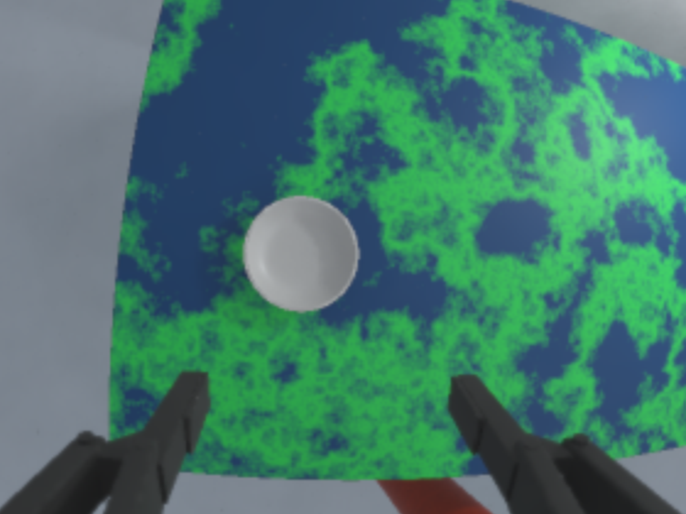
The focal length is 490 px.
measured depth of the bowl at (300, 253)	45.6 cm
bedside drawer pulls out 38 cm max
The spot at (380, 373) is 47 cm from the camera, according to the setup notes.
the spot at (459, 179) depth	49.9 cm
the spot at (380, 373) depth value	47 cm
